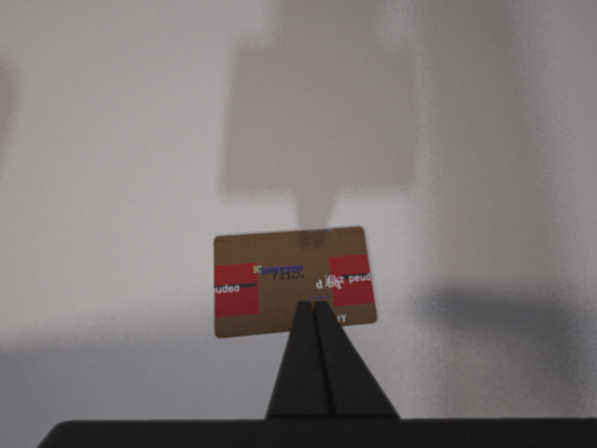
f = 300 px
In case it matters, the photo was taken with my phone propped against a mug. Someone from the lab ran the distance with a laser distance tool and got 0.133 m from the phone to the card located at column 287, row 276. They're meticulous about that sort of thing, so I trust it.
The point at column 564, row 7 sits 0.193 m from the camera.
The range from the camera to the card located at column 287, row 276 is 0.133 m.
